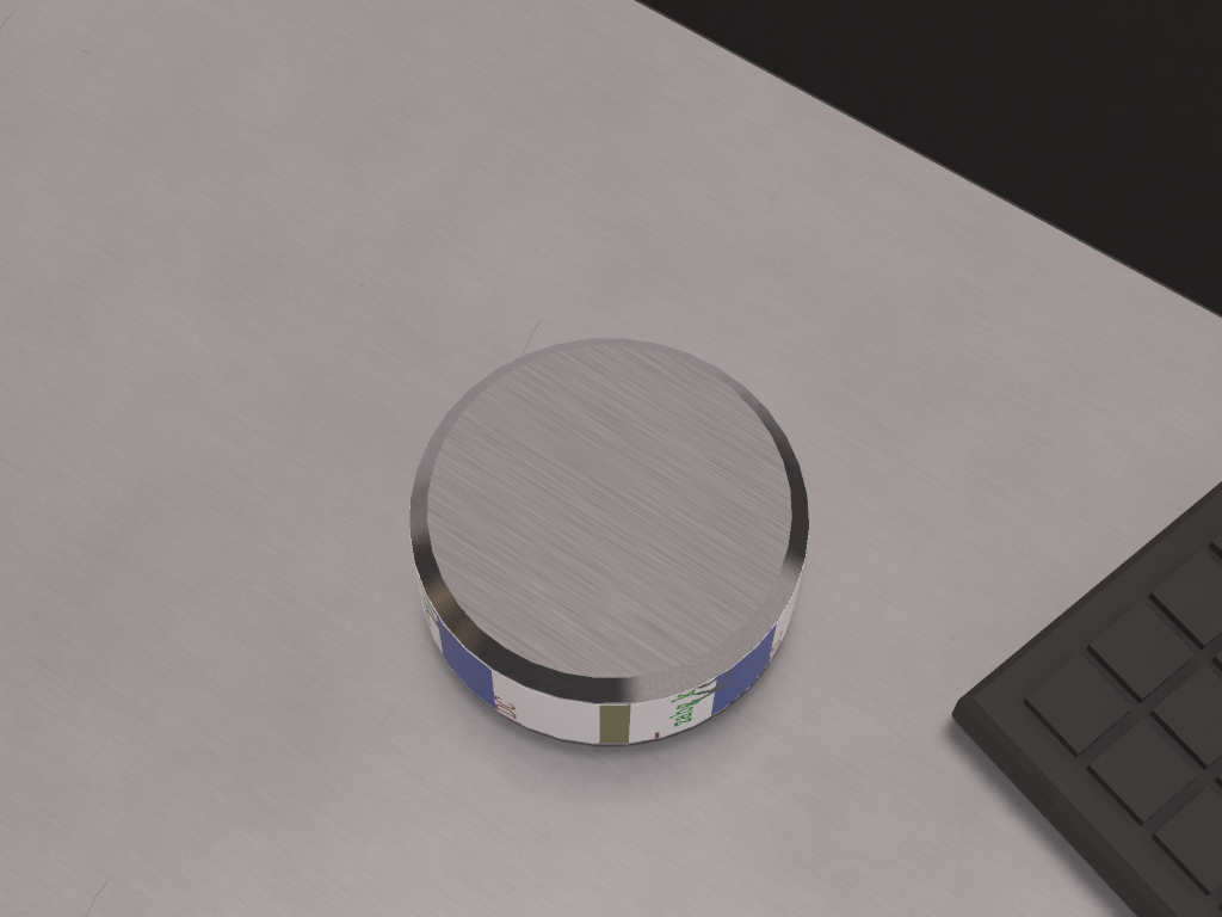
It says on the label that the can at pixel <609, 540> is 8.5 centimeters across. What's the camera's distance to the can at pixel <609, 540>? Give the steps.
True span = 8.5 cm (from the question)
Edges: (412, 549), (808, 533)
Apparent span = sqrt((808 - 412)**2 + (549 - 533)**2) = 396 px
Focal length ~ 2180 px
Depth = focal length * true span / apparent span = 2180 * 8.5 / 396 = 46.8 cm
